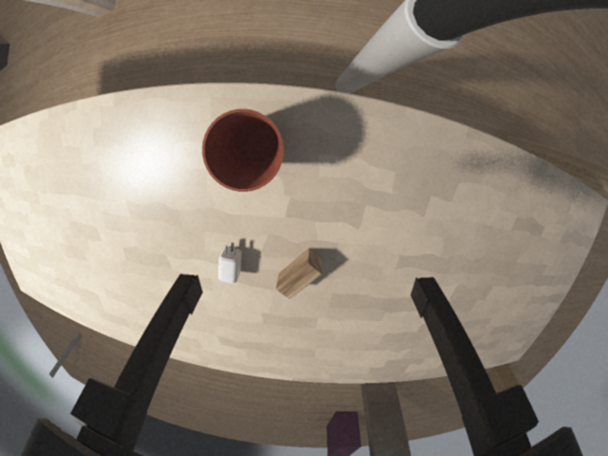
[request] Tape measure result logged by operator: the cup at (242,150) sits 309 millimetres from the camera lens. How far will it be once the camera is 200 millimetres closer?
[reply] 109 millimetres
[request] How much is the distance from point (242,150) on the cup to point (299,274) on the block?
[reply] 185 millimetres
